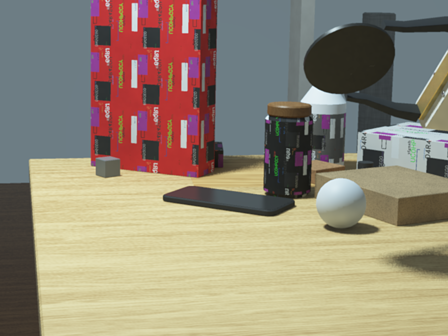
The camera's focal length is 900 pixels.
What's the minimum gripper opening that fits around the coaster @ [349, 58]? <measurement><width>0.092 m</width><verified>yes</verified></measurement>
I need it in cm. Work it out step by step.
Real size = 9.2 cm (your figure)
Answer: 9.2 cm
